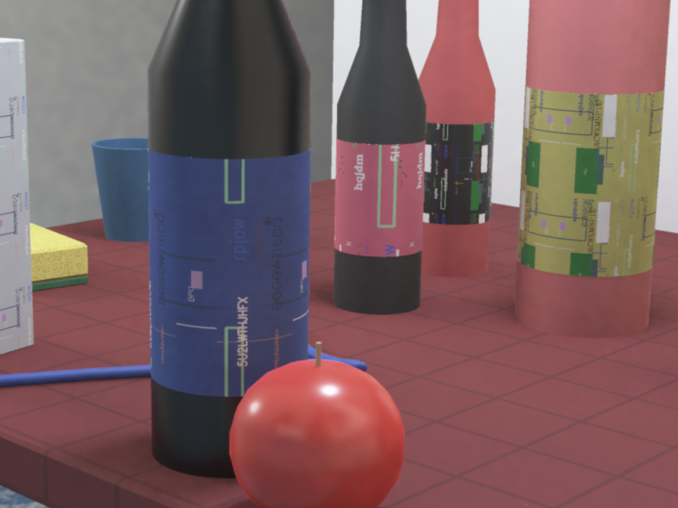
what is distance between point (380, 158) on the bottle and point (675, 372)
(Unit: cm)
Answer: 23.4cm.
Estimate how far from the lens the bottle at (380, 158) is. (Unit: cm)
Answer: 91.7cm.
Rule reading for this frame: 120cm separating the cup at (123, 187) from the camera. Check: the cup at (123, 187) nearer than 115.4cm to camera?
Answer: No.
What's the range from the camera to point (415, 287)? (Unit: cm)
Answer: 100.7cm.
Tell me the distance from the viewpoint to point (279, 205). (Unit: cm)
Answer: 66.8cm.
